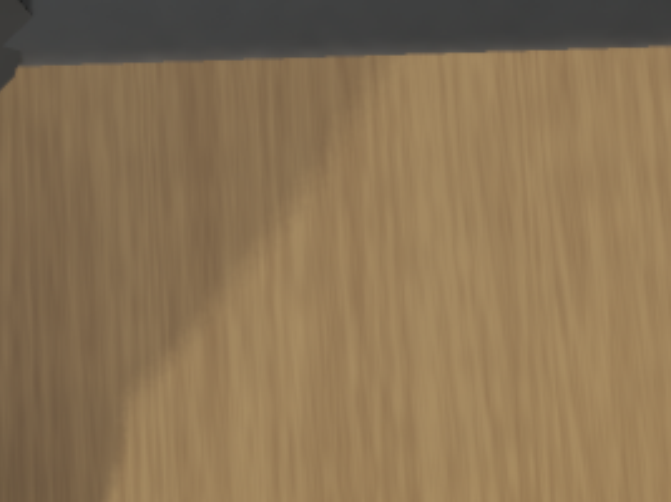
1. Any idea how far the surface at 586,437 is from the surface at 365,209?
Roughly 0.085 m
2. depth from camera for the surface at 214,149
Roughly 1.045 m
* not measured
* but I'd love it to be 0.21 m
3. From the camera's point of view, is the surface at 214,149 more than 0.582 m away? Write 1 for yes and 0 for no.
1
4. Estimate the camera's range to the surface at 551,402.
Roughly 1.02 m
